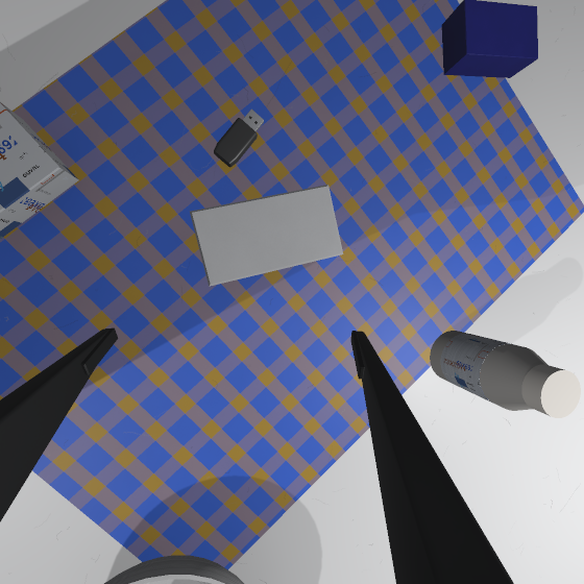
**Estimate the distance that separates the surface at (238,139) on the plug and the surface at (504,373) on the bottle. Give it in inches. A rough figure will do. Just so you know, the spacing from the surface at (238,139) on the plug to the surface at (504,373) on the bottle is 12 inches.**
That's given as 12 inches.

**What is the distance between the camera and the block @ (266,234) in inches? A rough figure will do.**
10 inches from the camera.

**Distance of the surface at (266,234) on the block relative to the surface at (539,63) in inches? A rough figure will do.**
15 inches

